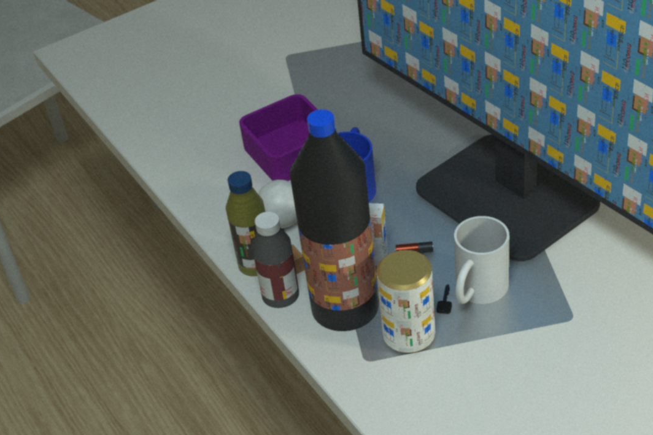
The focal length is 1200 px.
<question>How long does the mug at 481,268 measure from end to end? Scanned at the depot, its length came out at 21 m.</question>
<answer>That 21 m doesn't fit this picture. I'd estimate 0.11 m.</answer>
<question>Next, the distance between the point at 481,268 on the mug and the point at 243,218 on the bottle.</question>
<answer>approx. 0.31 m</answer>
